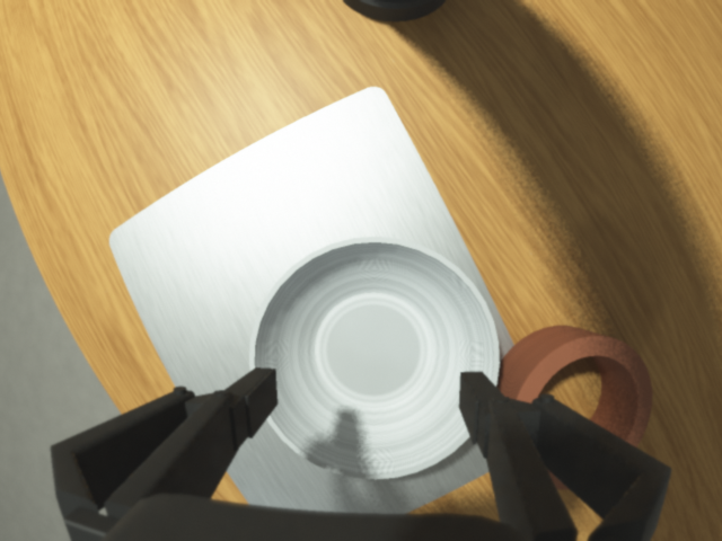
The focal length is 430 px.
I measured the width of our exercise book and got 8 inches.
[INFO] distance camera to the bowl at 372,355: 10 inches
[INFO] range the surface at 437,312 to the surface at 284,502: 7 inches
